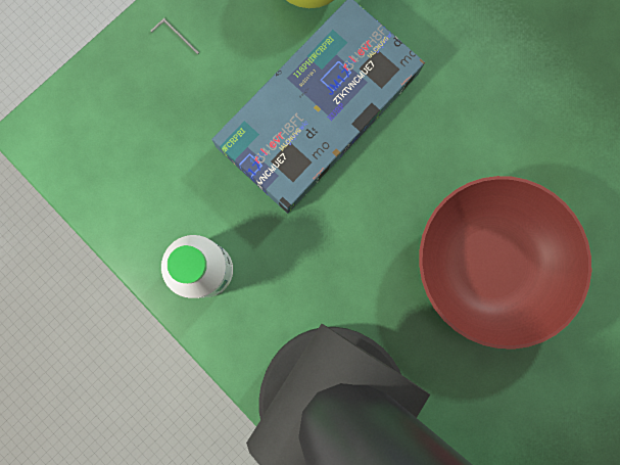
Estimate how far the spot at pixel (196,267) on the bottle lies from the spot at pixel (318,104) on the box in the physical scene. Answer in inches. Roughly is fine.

Approximately 8 inches.

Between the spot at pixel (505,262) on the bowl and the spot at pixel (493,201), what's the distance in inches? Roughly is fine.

Approximately 2 inches.

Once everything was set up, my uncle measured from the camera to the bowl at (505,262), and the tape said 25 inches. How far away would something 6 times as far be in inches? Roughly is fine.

150 inches.

